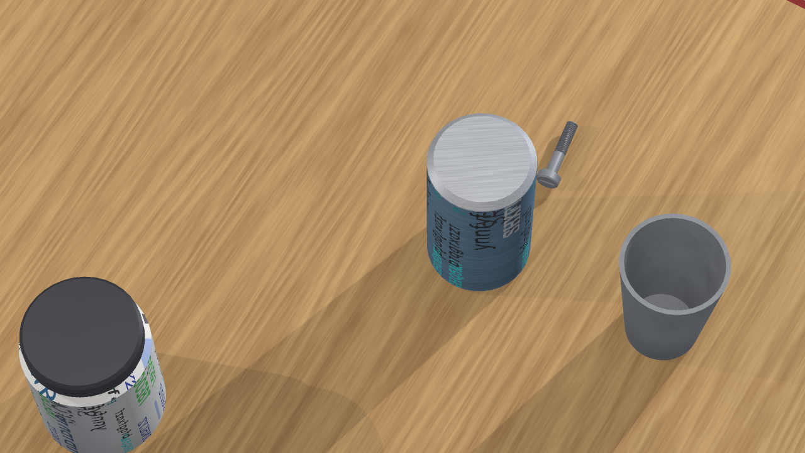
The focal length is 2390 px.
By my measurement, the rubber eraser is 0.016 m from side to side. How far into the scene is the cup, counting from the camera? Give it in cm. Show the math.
Actual size ~ 6.4 cm
Edges: (621, 291), (728, 281)
Apparent size = sqrt((728 - 621)**2 + (291 - 281)**2) = 107 px
Depth = focal length * actual size / apparent size = 2390 * 6.4 / 107 = 143.0 cm
